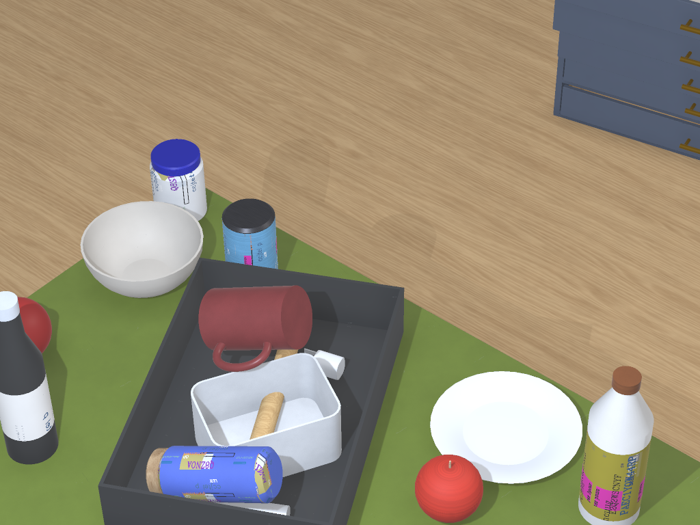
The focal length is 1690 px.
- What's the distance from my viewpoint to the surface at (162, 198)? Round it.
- 7 feet
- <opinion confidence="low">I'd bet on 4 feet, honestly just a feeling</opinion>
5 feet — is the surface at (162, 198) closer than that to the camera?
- no
